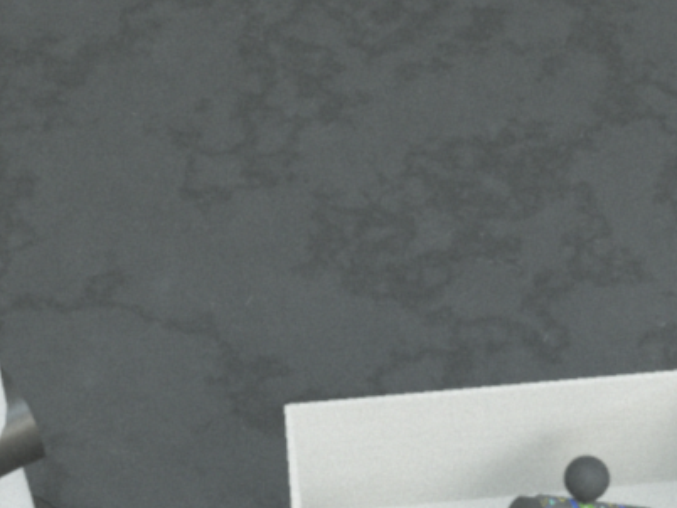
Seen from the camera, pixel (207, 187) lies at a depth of 215 centimetres.
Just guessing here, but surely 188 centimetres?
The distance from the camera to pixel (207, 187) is 215 centimetres.
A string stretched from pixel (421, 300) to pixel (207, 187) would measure 30 centimetres.
